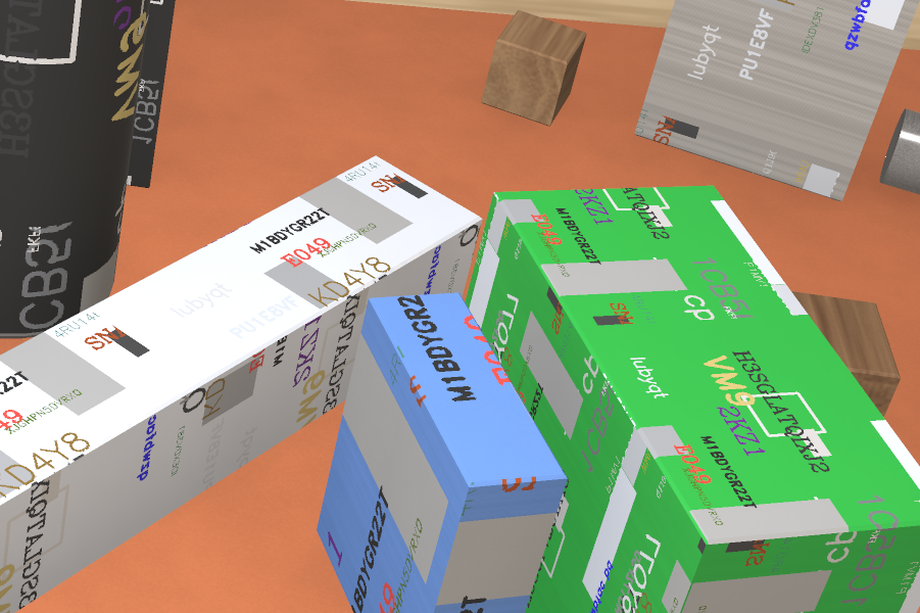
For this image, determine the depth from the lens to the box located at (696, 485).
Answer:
47.4 cm
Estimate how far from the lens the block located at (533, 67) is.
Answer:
73.3 cm
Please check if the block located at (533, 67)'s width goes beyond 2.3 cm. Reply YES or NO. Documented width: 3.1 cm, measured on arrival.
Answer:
YES
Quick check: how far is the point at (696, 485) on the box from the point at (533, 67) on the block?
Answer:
31 cm
